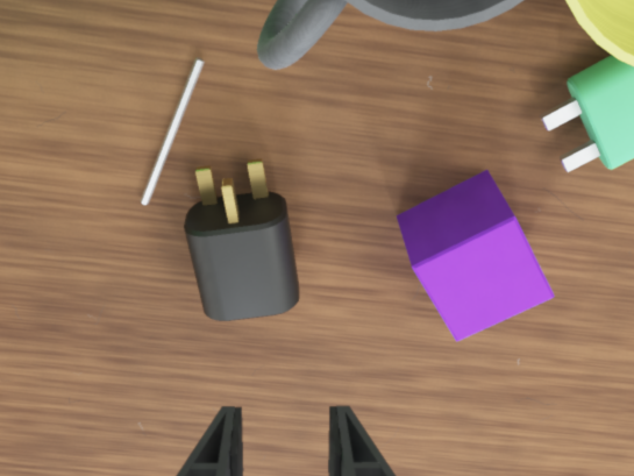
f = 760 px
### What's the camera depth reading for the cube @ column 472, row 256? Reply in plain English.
0.302 metres or so.

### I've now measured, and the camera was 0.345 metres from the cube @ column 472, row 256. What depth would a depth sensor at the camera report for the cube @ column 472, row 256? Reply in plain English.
0.345 metres.

